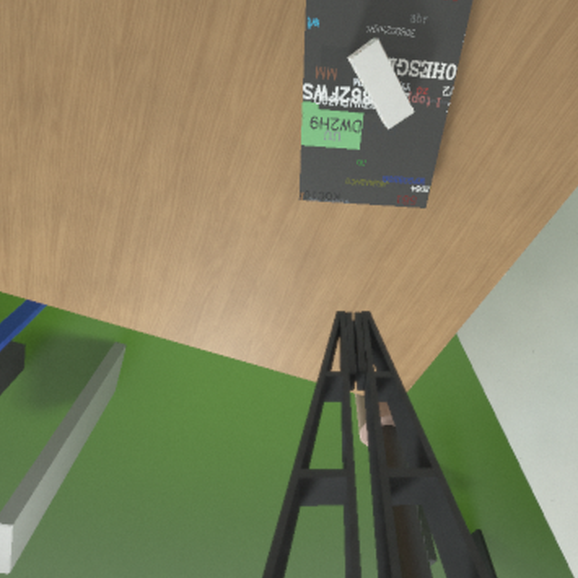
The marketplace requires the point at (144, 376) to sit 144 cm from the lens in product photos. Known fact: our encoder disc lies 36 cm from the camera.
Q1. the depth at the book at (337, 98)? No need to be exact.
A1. It's about 32 cm away.

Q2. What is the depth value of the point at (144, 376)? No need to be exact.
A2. It's roughly 195 cm from the lens.

